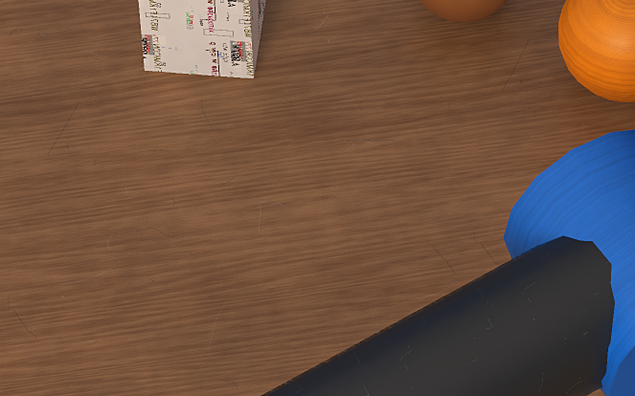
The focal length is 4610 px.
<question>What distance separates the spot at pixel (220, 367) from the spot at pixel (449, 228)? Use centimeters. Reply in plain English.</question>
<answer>The straight-line distance between the spot at pixel (220, 367) and the spot at pixel (449, 228) is 17 cm.</answer>
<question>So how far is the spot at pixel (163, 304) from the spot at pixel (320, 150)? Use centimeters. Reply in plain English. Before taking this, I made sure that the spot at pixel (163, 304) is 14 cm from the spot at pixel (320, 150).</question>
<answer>Straight-line distance, the spot at pixel (163, 304) to the spot at pixel (320, 150): 14 cm.</answer>
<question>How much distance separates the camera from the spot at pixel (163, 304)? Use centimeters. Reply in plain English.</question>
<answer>Along the camera's viewing axis, the spot at pixel (163, 304) is 261 cm out.</answer>
